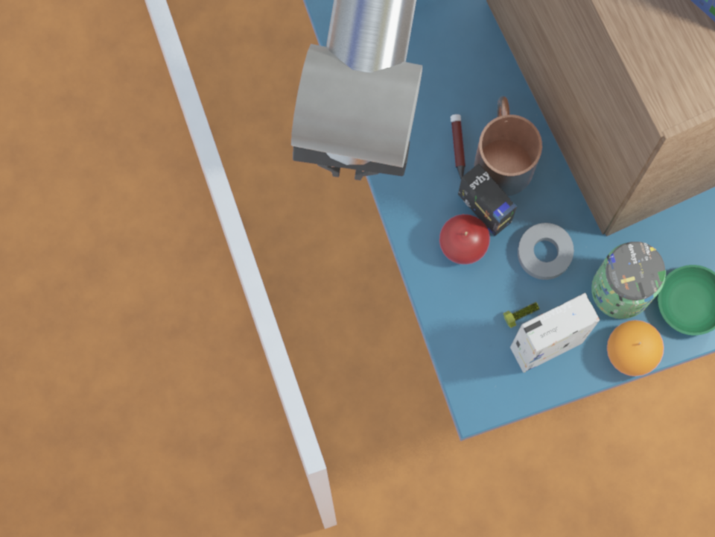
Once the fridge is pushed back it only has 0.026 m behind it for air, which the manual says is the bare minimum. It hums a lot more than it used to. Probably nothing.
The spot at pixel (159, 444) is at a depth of 3.07 m.
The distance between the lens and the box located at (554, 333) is 2.25 m.
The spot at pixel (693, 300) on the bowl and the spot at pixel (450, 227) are 0.32 m apart.
